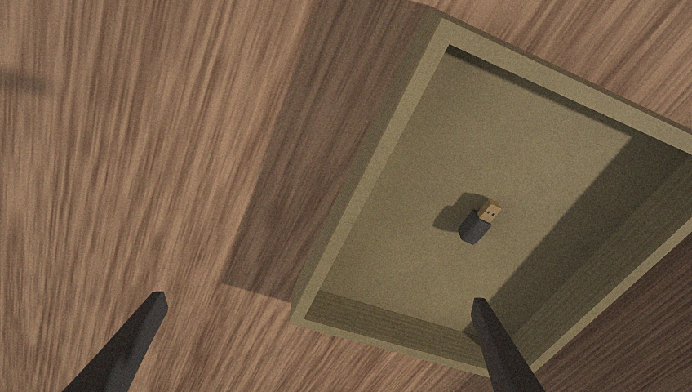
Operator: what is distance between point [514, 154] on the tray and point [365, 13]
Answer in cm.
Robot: Approximately 11.5 centimetres
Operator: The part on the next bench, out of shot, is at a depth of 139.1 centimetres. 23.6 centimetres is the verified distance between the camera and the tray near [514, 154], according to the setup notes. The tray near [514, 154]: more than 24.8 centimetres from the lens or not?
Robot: No
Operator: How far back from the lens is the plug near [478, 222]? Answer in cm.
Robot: Approximately 24.7 centimetres
